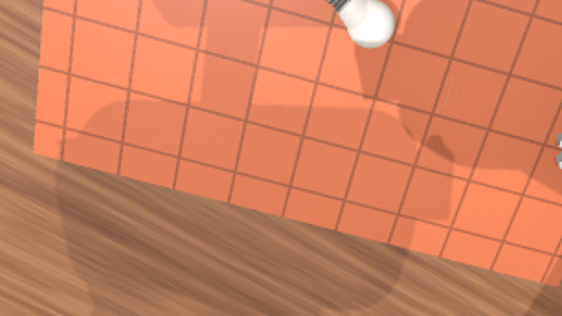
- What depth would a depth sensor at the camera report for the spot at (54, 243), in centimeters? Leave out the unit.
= 38.2
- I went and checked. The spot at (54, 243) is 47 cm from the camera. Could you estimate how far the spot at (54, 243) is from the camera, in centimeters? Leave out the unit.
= 47
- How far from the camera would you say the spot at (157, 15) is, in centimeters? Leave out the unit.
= 40.1
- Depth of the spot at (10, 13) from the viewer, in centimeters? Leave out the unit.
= 41.2
